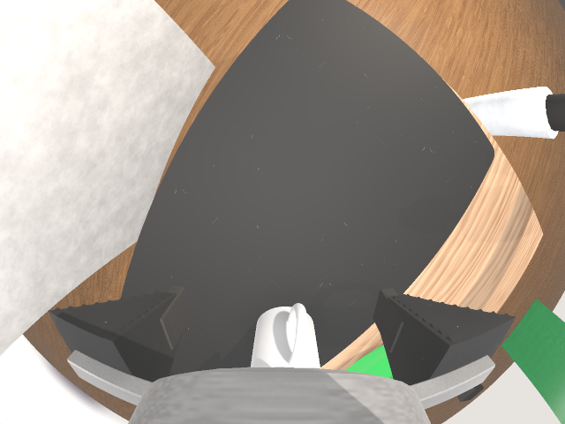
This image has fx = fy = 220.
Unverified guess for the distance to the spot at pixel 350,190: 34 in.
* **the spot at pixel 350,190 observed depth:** 7.9 in
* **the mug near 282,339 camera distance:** 7.4 in
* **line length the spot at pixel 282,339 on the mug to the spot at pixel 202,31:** 41.9 in
